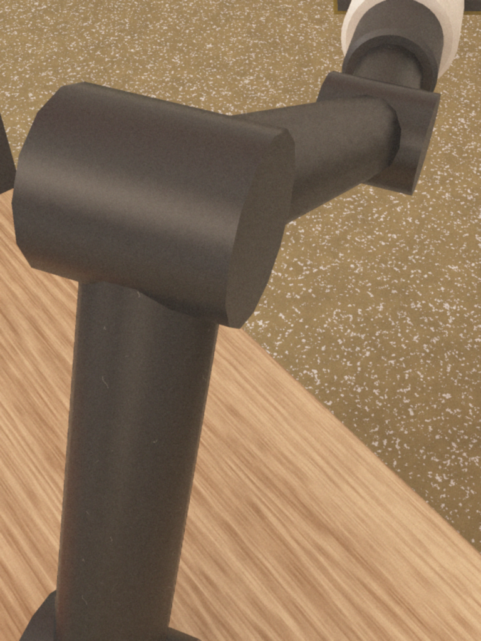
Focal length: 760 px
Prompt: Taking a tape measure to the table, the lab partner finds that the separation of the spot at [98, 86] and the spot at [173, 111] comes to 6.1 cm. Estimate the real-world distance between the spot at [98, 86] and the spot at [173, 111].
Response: 6.1 cm

